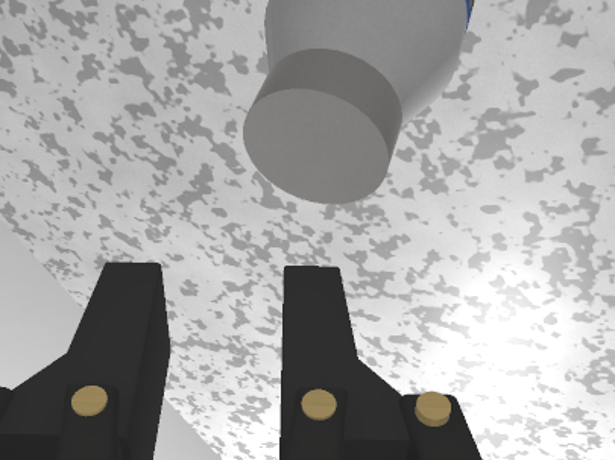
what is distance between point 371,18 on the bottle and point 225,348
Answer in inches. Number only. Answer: 13.1
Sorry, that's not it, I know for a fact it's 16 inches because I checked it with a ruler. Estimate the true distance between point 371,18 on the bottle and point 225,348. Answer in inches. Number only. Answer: 16
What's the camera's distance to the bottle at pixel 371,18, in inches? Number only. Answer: 7.6
